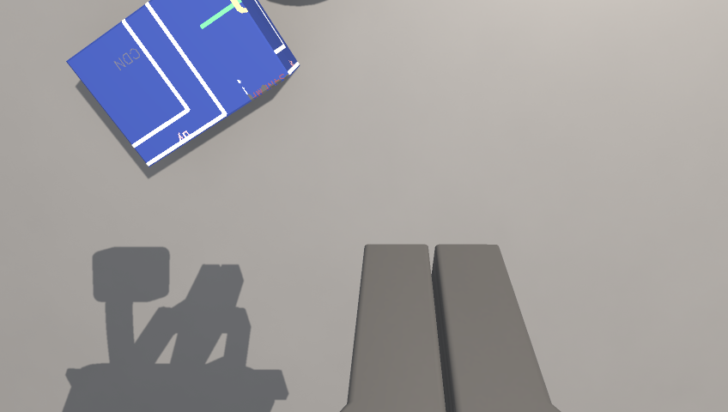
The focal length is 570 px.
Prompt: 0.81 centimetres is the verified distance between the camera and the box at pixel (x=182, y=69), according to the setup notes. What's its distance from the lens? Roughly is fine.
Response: It looks closer to 27 centimetres, so I'd double-check that 0.81 centimetres.

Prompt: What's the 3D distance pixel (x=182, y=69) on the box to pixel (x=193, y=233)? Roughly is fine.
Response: 11 centimetres

